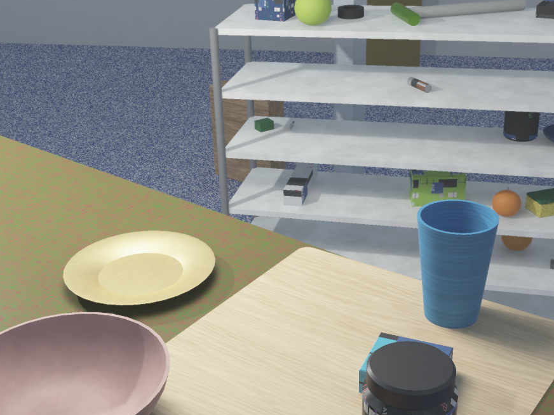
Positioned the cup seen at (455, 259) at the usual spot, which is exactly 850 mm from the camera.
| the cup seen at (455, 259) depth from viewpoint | 850 mm. |
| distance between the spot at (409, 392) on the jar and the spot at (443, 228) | 373 mm. |
